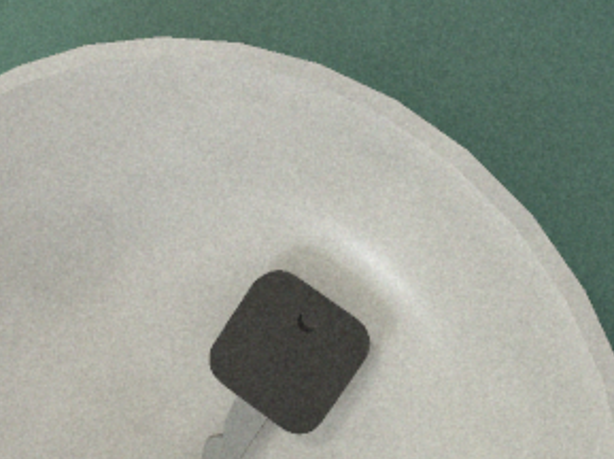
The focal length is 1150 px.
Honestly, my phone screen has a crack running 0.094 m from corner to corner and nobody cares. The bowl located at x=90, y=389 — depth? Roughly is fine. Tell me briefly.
Its depth is about 0.23 m.

